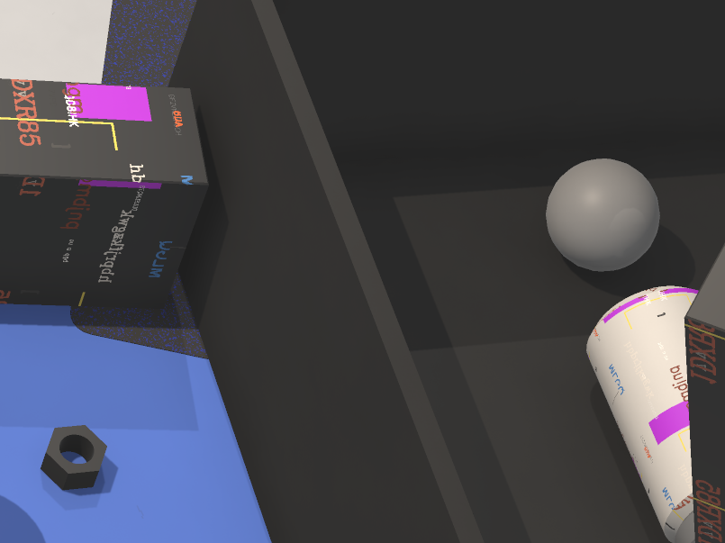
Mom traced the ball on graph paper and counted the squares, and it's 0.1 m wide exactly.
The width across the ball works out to 0.1 m.
